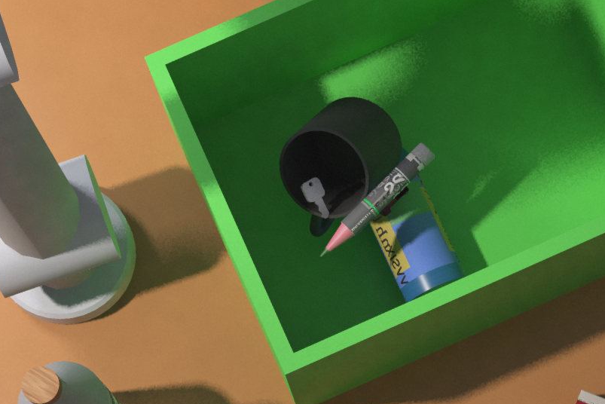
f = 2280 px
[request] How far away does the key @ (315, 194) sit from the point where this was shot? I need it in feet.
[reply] approximately 6.6 feet
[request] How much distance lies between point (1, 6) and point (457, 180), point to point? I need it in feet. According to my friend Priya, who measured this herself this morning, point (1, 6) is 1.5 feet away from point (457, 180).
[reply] 1.5 feet
